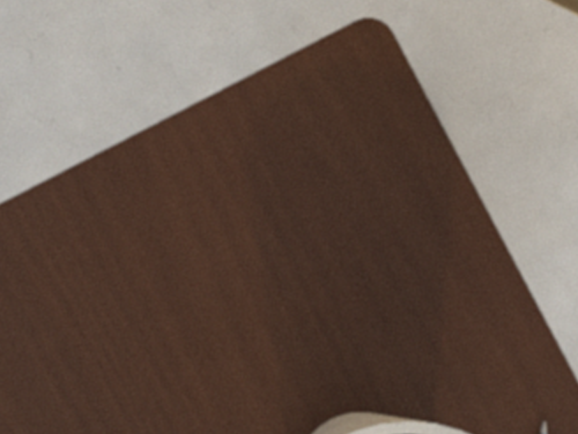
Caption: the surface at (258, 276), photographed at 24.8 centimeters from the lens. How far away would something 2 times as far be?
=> 49.6 centimeters
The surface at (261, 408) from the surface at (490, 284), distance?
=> around 8.8 centimeters
